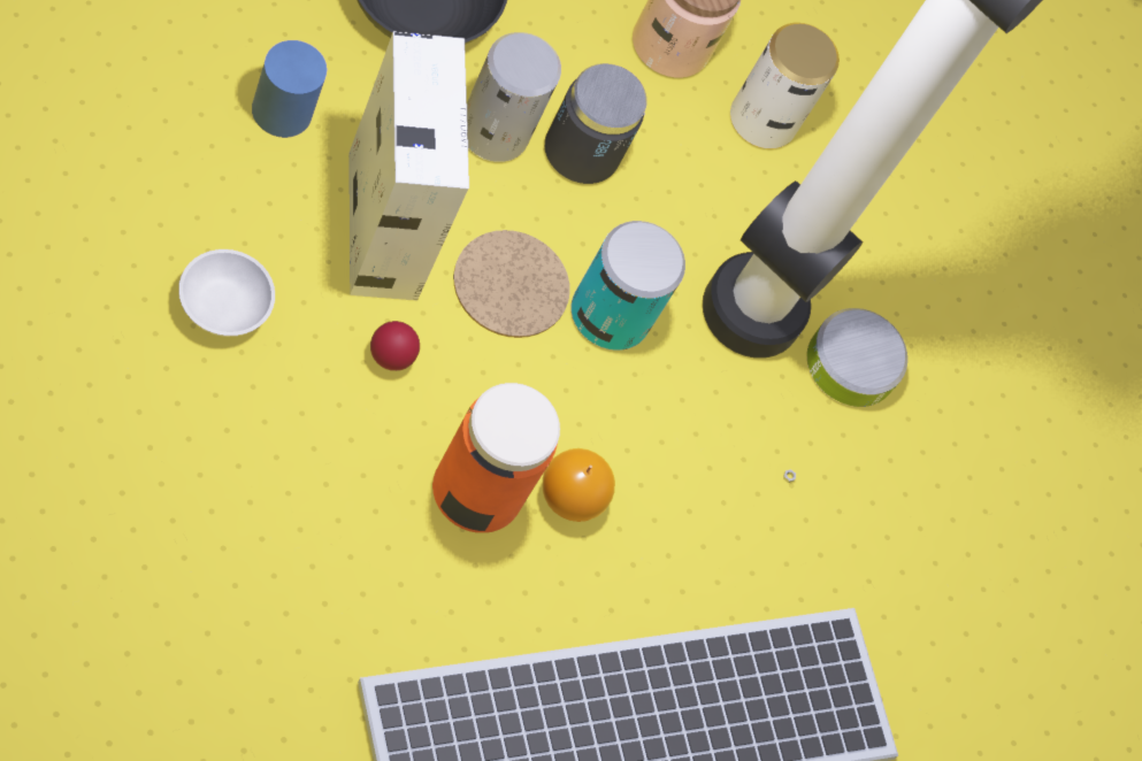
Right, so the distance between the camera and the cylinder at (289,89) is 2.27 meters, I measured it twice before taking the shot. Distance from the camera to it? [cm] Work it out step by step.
Depth ≈ 227.0 cm, as given
So the depth is 227.0 cm.
